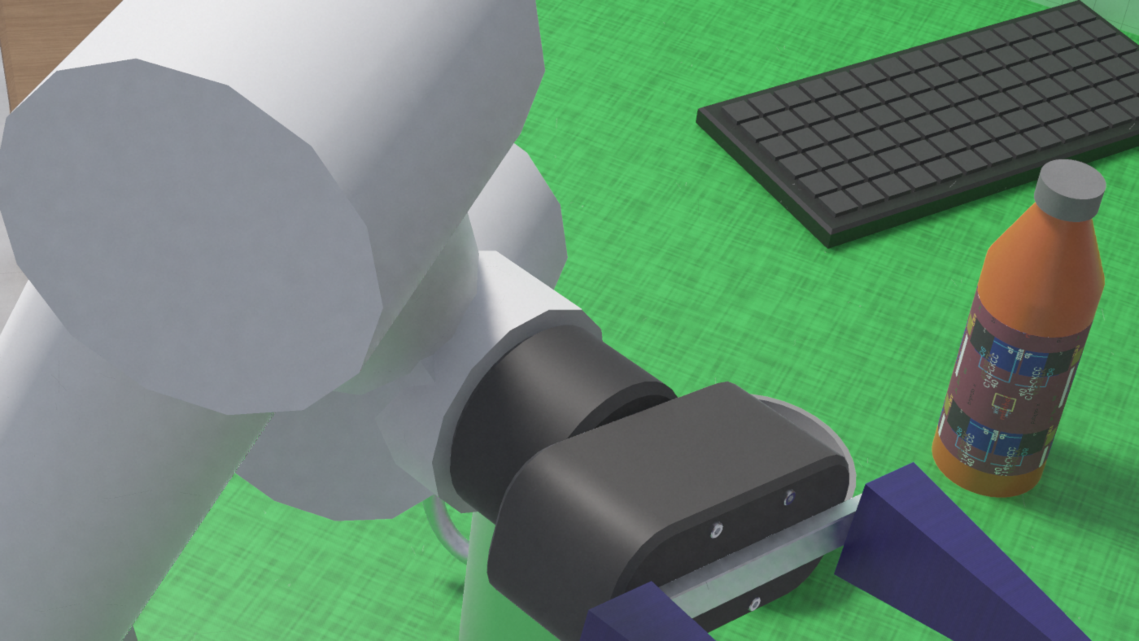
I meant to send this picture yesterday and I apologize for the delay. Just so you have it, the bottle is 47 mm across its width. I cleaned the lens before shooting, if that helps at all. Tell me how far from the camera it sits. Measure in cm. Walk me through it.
Actual size: about 4.7 cm (as stated)
Opposite edges: (970, 309), (1084, 345)
Apparent size = sqrt((1084 - 970)^2 + (345 - 309)^2) = 120 px
Focal length: about 2300 px
Depth = focal length * actual size / apparent size = 2300 * 4.7 / 120 = 90.1 cm
